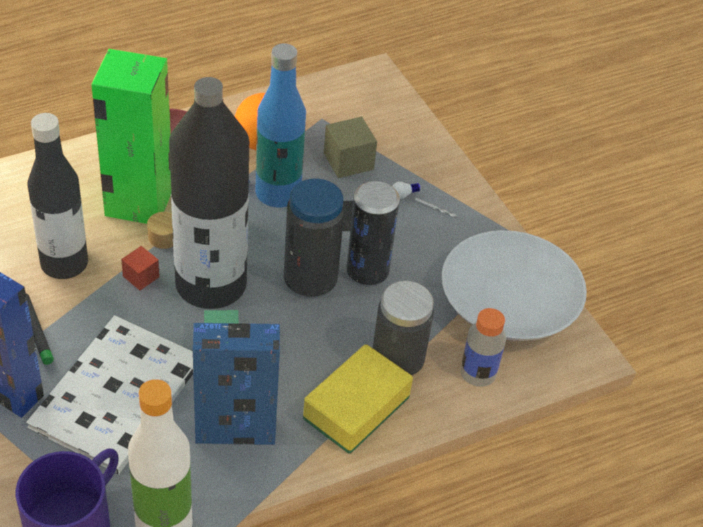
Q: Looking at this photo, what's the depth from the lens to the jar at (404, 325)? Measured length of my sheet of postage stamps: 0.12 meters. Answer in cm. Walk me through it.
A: Real size ≈ 9.8 cm
Opposite edges: (395, 364), (411, 281)
Size in the image = √((411 - 395)² + (364 - 281)²) = 85 px
Focal length ≈ 1280 px
Depth = focal length × real size / size in the image = 1280 × 9.8 / 85 = 147.6 cm
